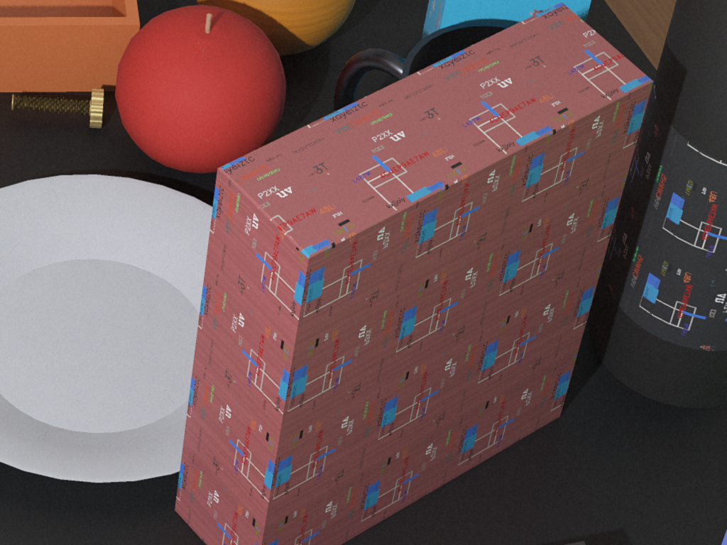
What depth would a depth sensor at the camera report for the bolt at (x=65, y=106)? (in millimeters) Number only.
1343
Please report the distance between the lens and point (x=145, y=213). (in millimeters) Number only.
1297
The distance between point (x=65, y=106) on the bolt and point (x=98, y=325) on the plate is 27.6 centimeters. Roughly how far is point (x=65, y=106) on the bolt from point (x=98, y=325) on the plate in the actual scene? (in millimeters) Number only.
276
